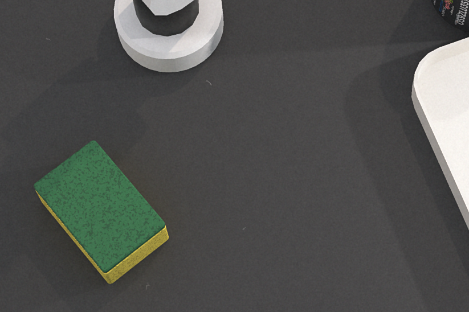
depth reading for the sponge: 1.107 m
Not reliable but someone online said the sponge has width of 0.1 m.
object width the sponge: 0.064 m
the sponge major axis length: 0.1 m
